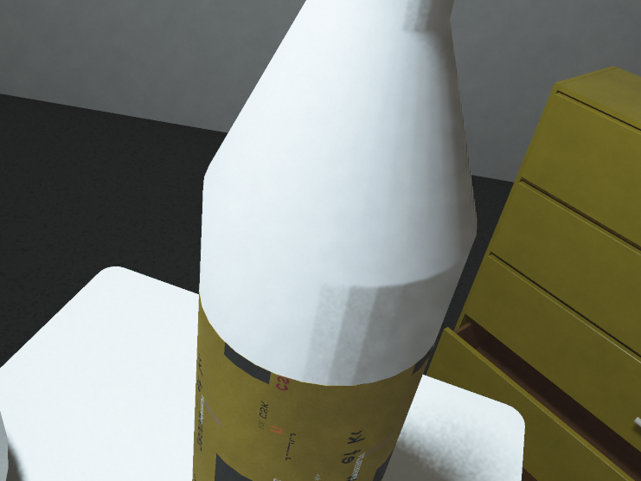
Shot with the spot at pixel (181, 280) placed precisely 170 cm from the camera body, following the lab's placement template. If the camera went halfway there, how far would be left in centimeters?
85 centimetres
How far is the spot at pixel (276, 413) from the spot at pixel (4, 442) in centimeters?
~14.5 centimetres
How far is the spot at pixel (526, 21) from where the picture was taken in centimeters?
~206.9 centimetres
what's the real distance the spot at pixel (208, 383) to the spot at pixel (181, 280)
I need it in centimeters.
~156 centimetres
